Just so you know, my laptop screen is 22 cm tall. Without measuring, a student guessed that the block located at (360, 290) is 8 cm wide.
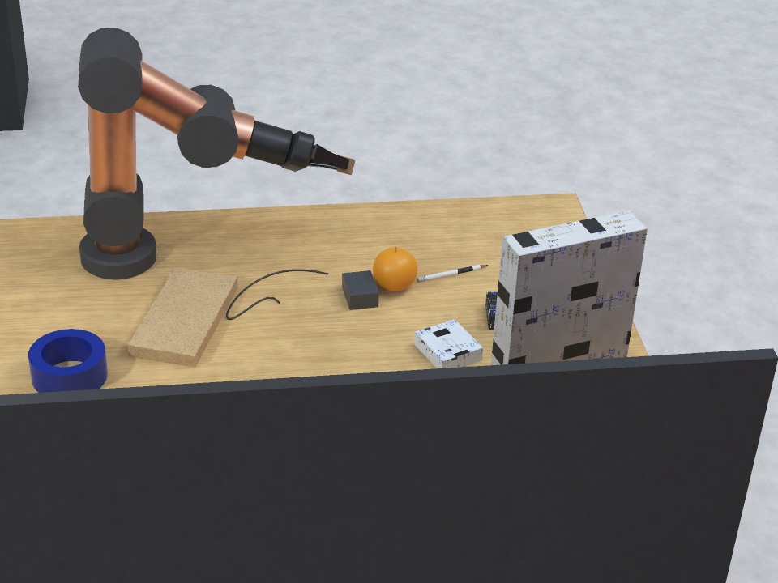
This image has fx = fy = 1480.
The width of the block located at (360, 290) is 6 cm.
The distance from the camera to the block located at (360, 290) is 244 cm.
